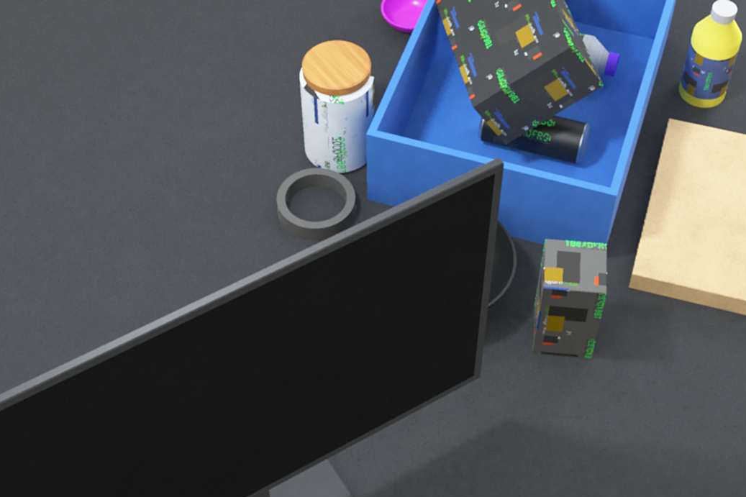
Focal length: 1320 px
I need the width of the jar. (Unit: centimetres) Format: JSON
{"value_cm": 8.6}

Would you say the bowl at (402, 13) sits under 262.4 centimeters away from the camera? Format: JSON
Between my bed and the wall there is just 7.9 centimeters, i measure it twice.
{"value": true}

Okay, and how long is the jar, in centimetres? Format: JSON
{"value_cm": 16.7}

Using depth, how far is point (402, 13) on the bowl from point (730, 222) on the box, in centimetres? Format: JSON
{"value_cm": 55.5}

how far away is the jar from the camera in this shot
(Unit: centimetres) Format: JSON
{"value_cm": 157.2}

